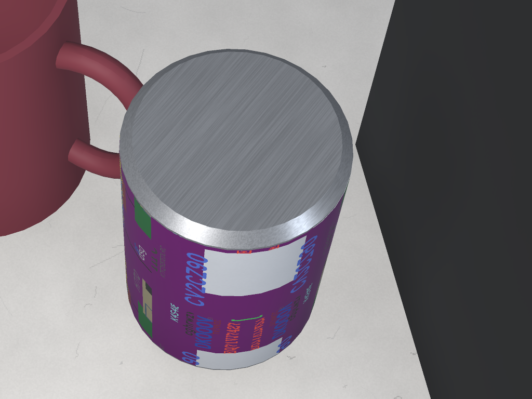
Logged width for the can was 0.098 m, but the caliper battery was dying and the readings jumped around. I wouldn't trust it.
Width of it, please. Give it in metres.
About 0.073 m.
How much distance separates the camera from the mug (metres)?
About 0.419 m from the camera.
